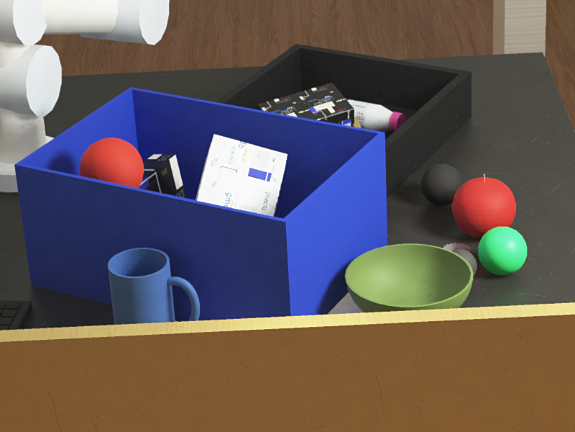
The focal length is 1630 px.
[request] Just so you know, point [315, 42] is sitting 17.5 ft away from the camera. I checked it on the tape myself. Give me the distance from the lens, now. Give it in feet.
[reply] According to the information above, 17.5 ft.
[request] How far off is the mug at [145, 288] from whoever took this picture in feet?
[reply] 7.4 ft from the camera.
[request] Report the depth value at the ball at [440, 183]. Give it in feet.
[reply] The depth is 8.6 ft.
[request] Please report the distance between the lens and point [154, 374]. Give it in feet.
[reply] The depth is 5.9 ft.
